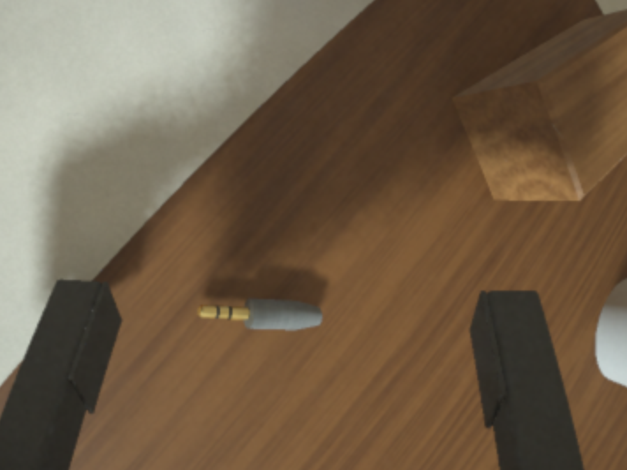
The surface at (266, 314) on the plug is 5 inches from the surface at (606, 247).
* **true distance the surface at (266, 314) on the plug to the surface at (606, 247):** 5 inches
